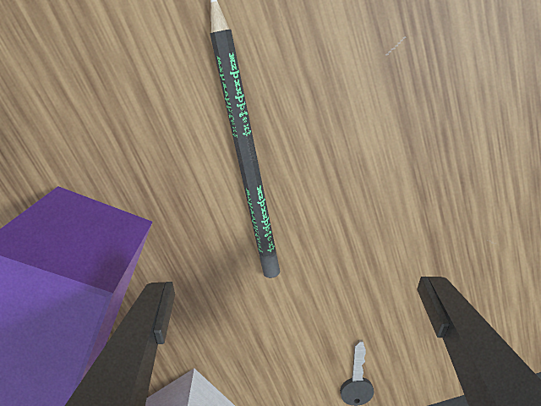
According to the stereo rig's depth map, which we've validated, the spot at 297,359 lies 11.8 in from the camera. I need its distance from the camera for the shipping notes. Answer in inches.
11.8 in

